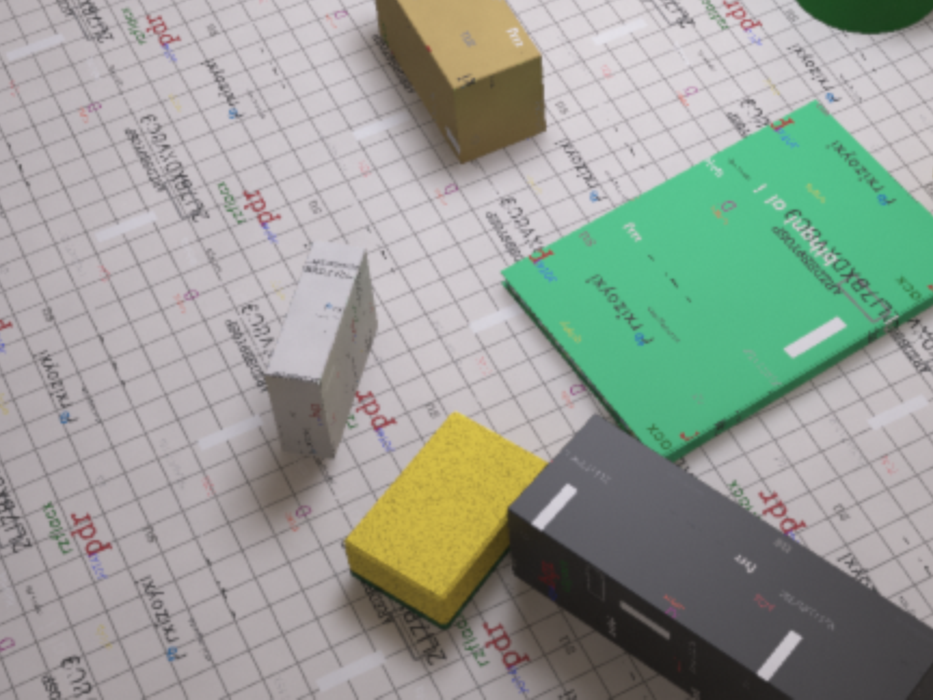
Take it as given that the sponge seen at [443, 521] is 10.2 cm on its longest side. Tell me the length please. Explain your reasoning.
Real size ≈ 10.2 cm (given)
So the length is 10.2 cm.
